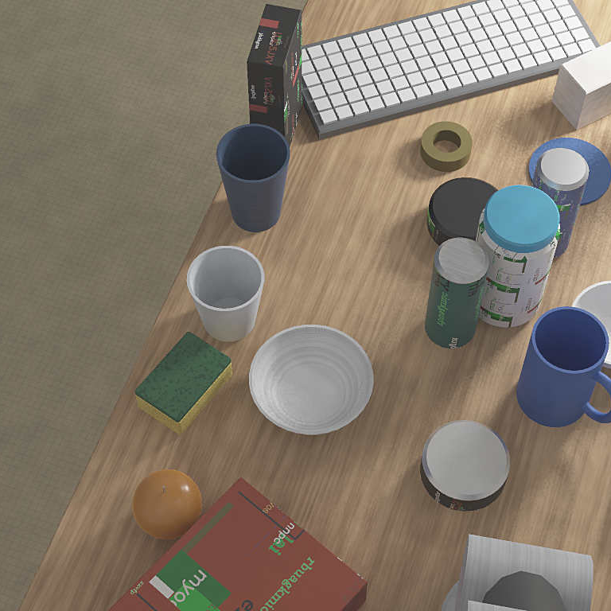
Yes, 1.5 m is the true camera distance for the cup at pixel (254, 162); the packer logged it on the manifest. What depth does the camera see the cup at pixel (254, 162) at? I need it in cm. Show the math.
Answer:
Depth = 150.0 cm, as given
Answer: 150.0 cm
